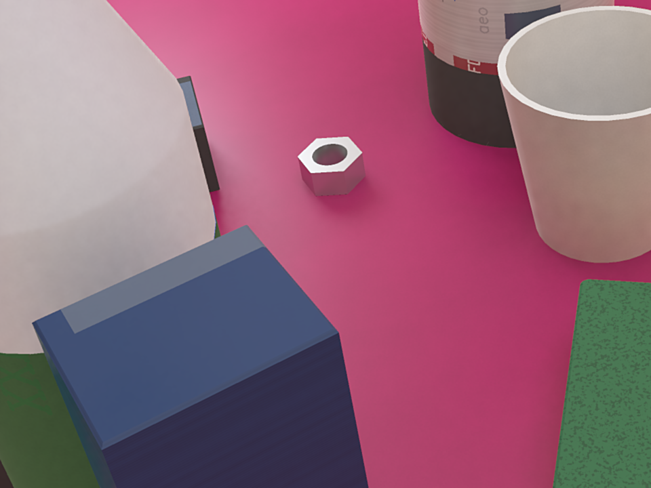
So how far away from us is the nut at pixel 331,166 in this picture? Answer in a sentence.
The range from the camera to the nut at pixel 331,166 is 556 millimetres.

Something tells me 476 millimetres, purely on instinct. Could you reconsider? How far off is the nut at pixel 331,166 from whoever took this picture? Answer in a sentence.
The scene depth at the nut at pixel 331,166 is 556 millimetres.

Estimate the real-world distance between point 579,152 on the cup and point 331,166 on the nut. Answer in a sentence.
A straight line from point 579,152 on the cup to point 331,166 on the nut would be 133 millimetres long.

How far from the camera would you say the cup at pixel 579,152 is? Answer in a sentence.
Relative to the camera, the cup at pixel 579,152 sits at a depth of 459 millimetres.

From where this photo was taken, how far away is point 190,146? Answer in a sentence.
Along the camera's viewing axis, point 190,146 is 294 millimetres out.

